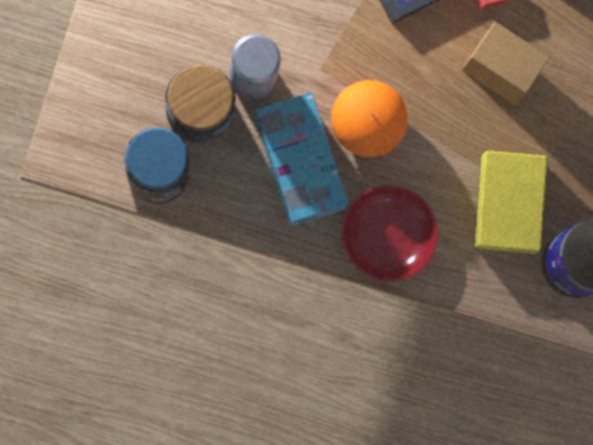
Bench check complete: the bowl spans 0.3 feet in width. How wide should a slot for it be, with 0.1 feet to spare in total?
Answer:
0.4 feet.
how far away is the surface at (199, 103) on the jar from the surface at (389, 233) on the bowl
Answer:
0.8 feet.
